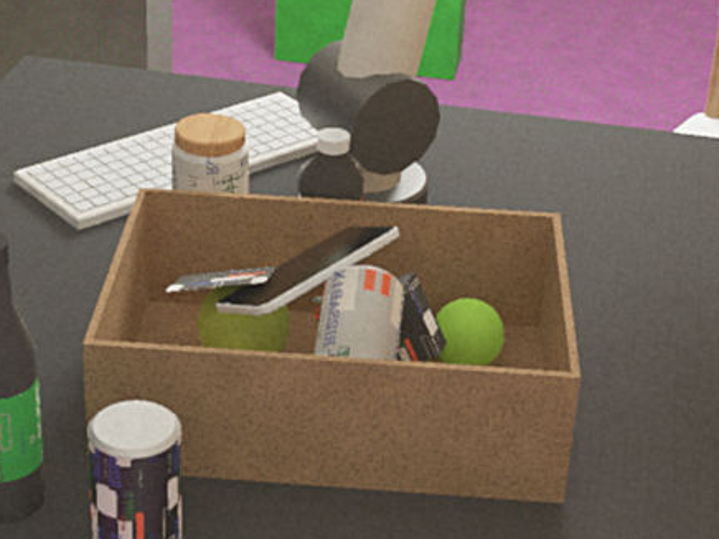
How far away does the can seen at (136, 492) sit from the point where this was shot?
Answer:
around 1.134 m
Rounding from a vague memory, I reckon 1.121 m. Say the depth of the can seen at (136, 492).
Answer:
around 1.134 m
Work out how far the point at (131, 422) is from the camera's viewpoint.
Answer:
around 1.146 m
